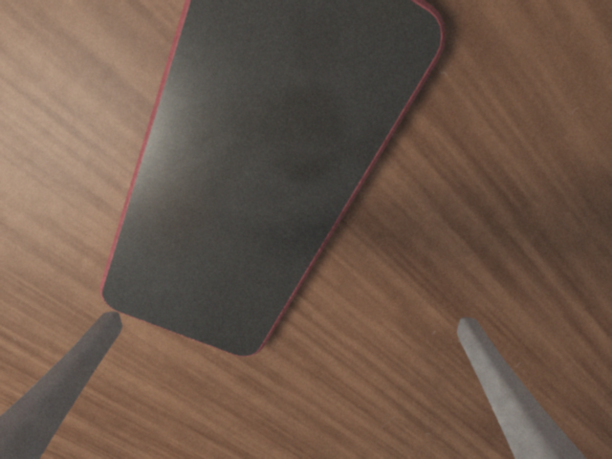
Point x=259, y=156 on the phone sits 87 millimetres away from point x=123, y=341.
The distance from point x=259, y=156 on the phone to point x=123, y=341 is 87 millimetres.
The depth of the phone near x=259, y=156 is 91 millimetres.
